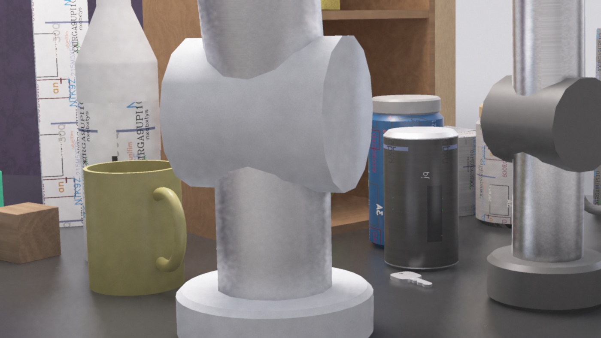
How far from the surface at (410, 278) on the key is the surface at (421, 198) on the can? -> ~2.8 in
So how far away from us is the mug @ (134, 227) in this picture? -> ~32.4 in
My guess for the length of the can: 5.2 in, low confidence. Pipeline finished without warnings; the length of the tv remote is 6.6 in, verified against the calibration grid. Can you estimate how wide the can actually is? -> ~2.5 in
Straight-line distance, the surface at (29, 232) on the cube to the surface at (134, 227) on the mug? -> ~7.1 in
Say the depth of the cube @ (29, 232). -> ~37.6 in
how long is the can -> ~5 in
